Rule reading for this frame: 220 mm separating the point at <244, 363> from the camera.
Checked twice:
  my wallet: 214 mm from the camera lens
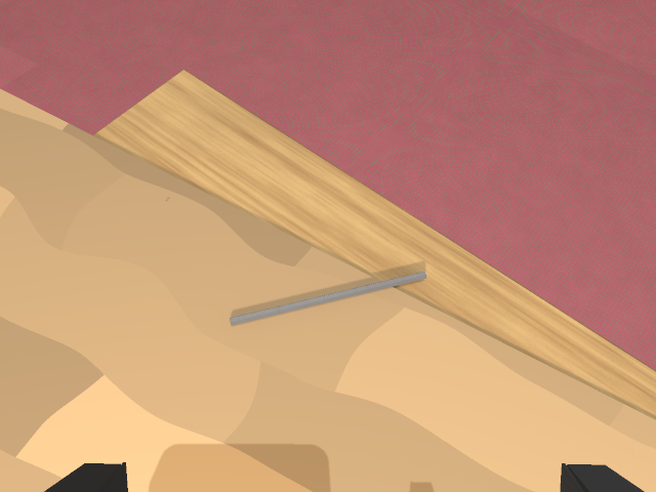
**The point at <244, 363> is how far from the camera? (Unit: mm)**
220 mm

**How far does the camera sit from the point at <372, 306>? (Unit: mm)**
~235 mm

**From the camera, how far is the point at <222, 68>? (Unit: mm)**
~1498 mm

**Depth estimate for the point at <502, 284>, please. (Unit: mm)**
~245 mm

